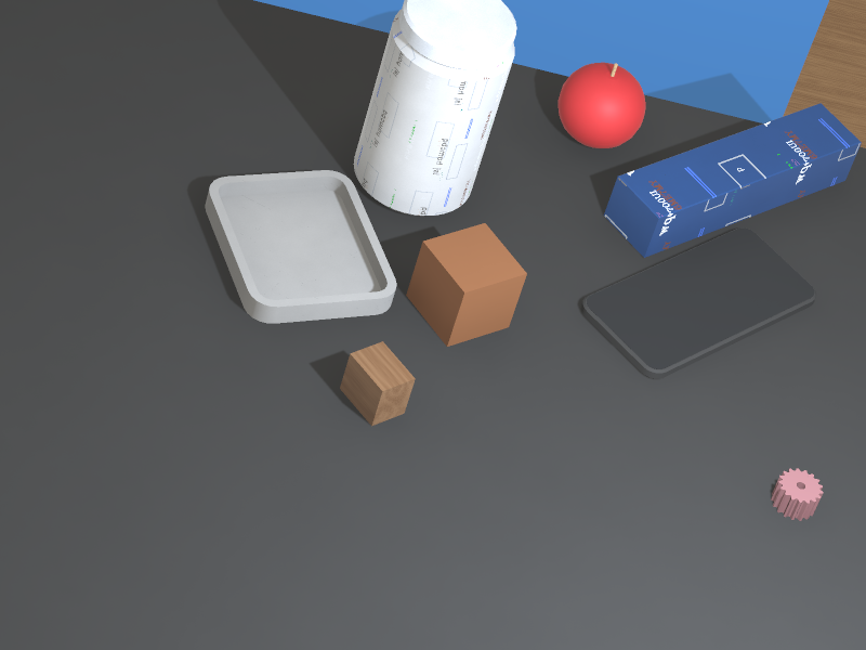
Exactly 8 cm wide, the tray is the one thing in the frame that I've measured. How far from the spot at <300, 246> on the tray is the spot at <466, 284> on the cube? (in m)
0.1 meters
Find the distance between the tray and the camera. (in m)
1.59 meters
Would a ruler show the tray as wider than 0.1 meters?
no
